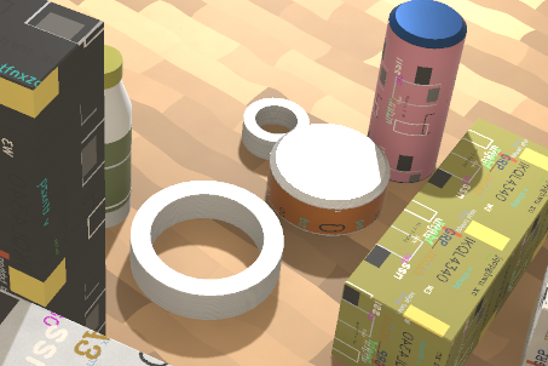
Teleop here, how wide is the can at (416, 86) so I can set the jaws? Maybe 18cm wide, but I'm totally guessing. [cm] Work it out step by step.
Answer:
Depth ~ 81.6 cm
Edge pixels: (377, 82), (450, 99)
Size in pixels = sqrt((450 - 377)**2 + (99 - 82)**2) = 75 px
Focal length ~ 1180 px
Actual size = depth * size in pixels / focal length = 81.6 * 75 / 1180 = 5.2 cm
